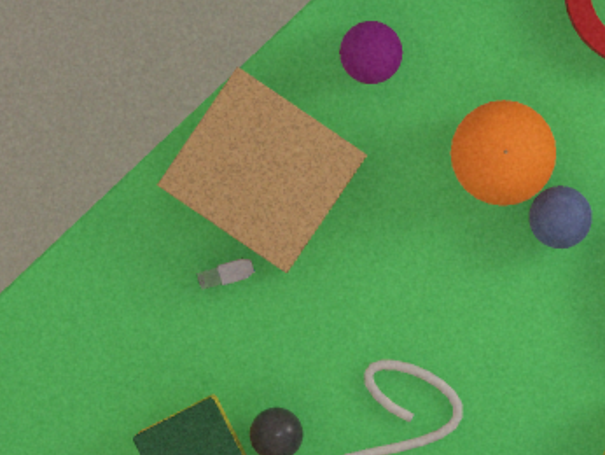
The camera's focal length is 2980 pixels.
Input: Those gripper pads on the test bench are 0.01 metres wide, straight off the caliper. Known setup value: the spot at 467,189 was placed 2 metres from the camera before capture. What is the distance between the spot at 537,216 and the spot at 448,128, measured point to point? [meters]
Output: Roughly 0.09 metres
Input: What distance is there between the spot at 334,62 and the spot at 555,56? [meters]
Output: Roughly 0.15 metres
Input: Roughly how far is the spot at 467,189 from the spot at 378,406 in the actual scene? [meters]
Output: Roughly 0.17 metres
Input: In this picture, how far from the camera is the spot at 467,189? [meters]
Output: 2 metres
